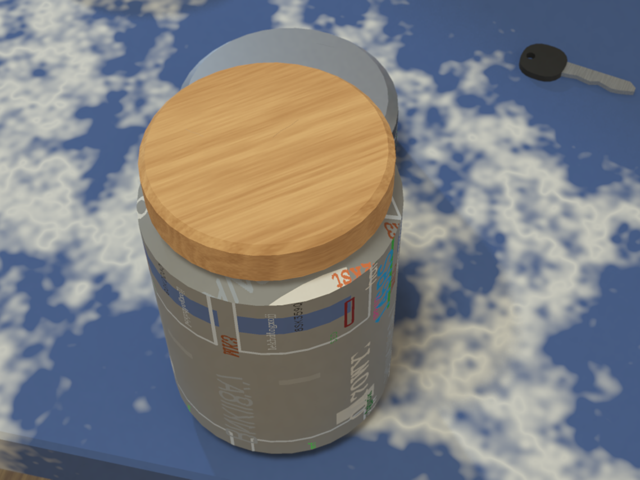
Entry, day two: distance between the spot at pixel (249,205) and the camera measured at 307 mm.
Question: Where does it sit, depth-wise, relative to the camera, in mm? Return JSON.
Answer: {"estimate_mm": 307}

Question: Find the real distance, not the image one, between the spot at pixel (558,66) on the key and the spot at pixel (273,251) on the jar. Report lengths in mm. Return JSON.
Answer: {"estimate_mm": 264}

